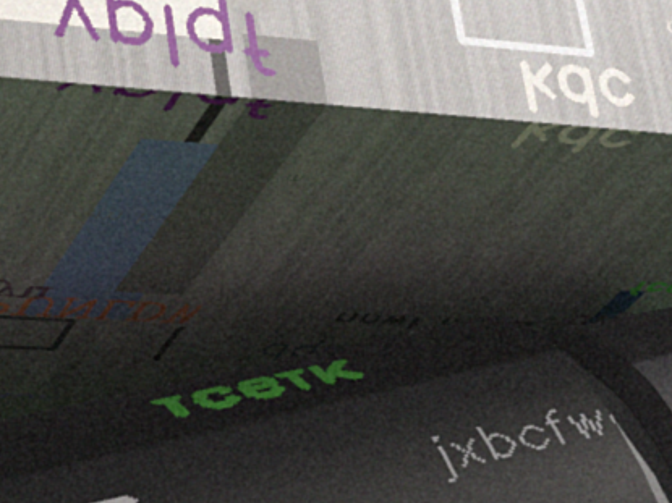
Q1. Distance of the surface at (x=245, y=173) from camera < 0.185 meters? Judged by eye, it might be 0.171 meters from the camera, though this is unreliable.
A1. no

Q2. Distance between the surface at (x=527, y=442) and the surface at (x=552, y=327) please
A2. approx 0.044 meters

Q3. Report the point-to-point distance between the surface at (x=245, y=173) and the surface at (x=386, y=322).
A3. Just about 0.036 meters.

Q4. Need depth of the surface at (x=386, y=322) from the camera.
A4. The surface at (x=386, y=322) sits about 0.265 meters away.

